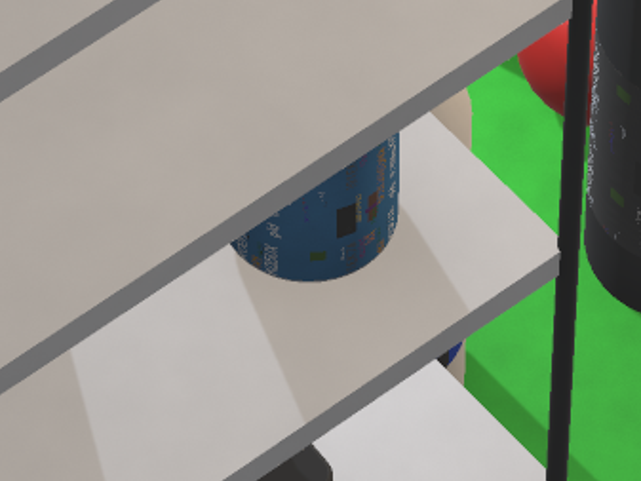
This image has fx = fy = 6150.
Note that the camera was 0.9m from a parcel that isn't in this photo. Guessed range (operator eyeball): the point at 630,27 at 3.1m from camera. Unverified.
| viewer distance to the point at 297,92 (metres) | 2.1 |
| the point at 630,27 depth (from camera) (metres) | 2.5 |
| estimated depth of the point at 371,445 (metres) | 2.4 |
